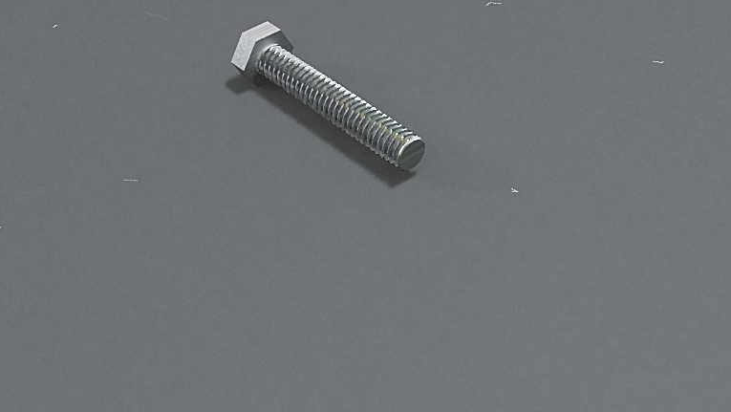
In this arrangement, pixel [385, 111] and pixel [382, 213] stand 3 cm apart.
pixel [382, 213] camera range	22 cm
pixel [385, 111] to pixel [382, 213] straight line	3 cm
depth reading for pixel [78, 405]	19 cm
